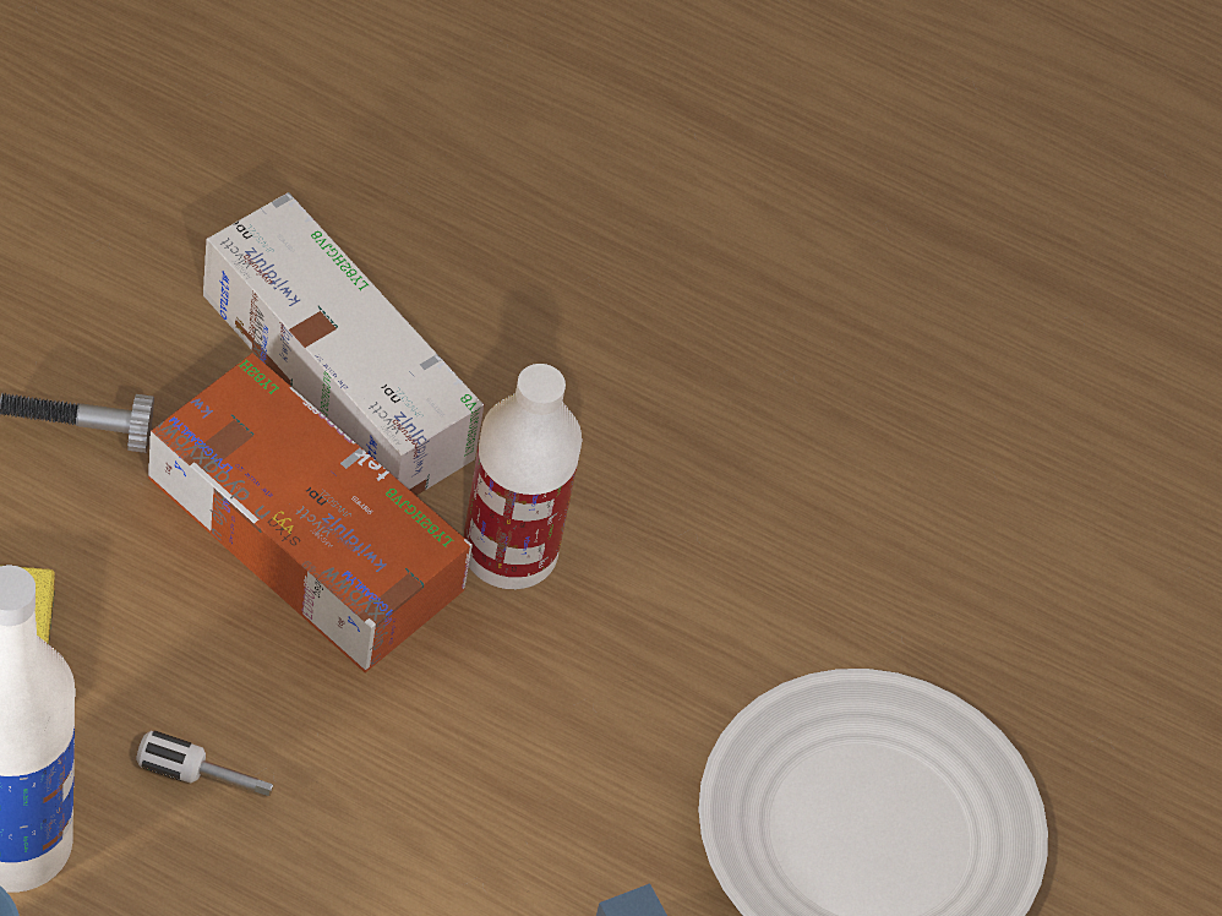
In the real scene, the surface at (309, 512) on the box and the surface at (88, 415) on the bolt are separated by 0.17 metres, point to point.
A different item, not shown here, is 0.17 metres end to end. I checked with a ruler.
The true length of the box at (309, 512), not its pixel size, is 0.21 metres.
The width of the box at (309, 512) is 0.11 metres.
